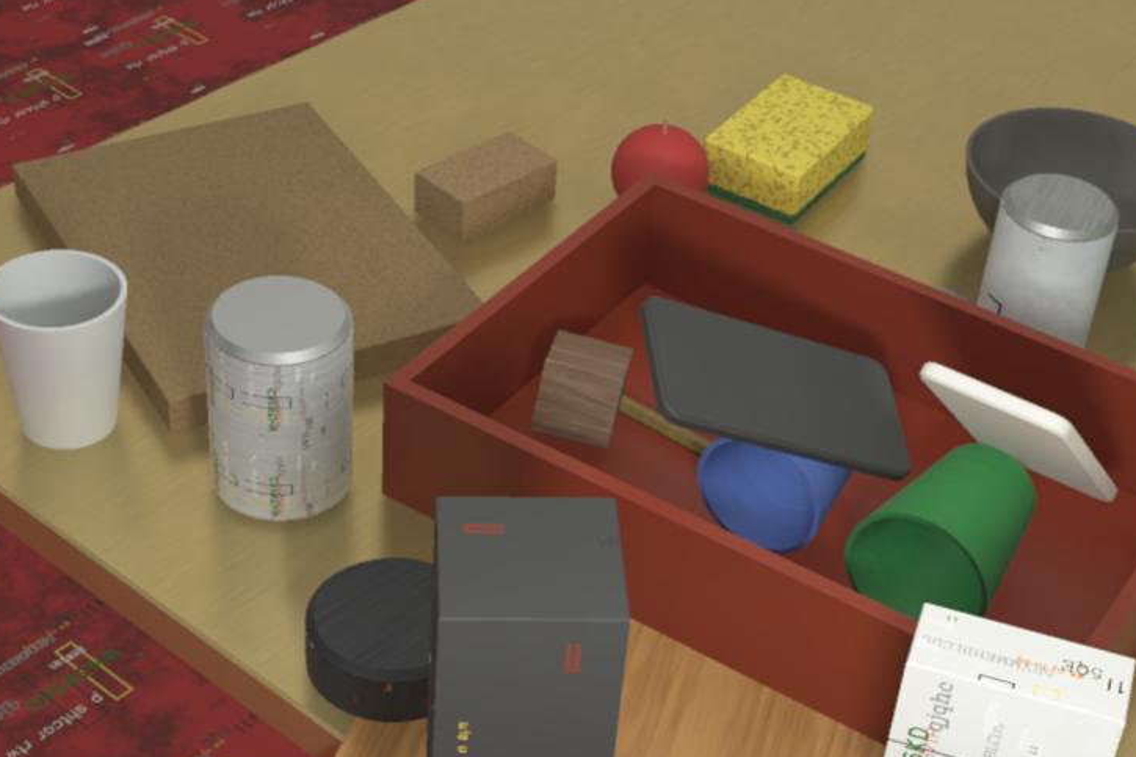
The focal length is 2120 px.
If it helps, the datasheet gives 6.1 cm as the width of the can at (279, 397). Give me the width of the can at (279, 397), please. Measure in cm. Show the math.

True size ≈ 6.1 cm, as given
Answer: 6.1 cm
